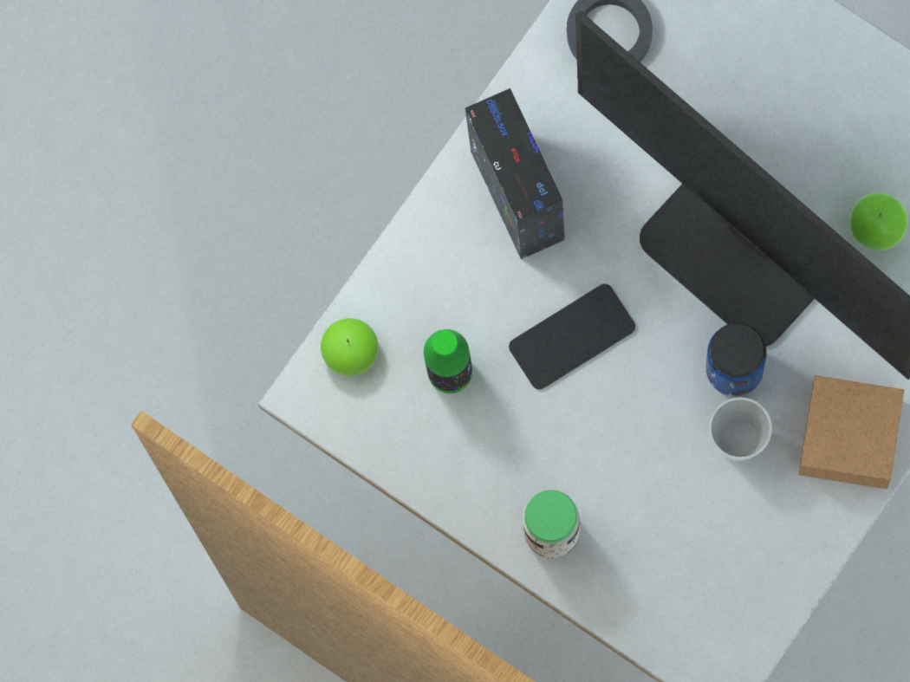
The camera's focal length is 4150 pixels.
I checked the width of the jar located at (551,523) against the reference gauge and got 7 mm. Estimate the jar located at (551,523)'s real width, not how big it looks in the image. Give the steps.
7 mm can't be right, so I'll go by the picture.
Depth: about 498.6 cm
Edges: (523, 523), (579, 523)
Size in pixels = 579 - 523 = 56 px
Real size = depth * size in pixels / focal length = 498.6 * 56 / 4150 = 6.7 cm
